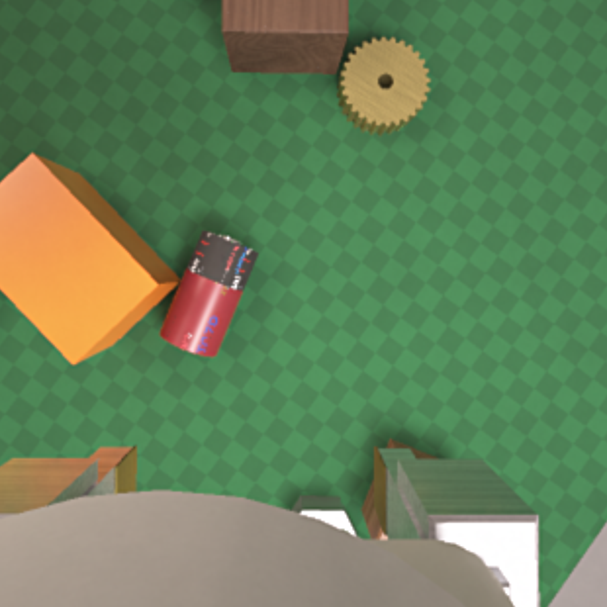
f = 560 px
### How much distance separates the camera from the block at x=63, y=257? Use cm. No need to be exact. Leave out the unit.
26

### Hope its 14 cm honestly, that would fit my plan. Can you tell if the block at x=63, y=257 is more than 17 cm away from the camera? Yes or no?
Yes

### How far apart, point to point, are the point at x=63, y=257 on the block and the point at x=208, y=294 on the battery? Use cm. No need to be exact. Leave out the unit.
7

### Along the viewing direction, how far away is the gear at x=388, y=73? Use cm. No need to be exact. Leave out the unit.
29

